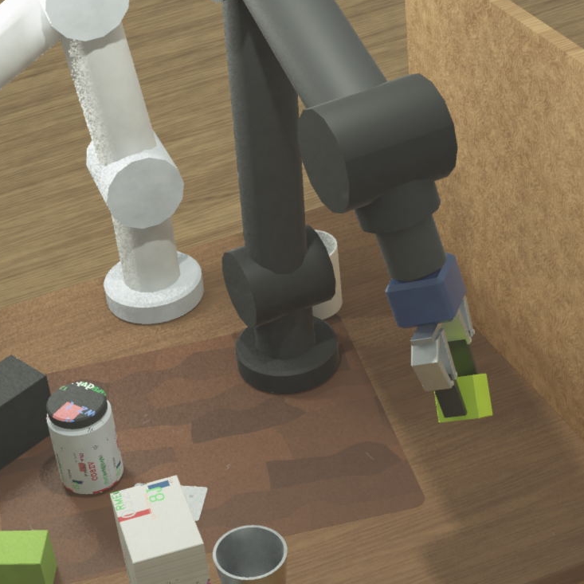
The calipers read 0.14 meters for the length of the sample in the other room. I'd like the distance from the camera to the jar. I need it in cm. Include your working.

Physical size ≈ 13.0 cm
Edge pixels: (72, 383), (96, 493)
Size in the image = √((96 - 72)² + (493 - 383)²) = 113 px
Focal length ≈ 1470 px
Depth = focal length · physical size / size in the image = 1470 · 13.0 / 113 = 169.1 cm
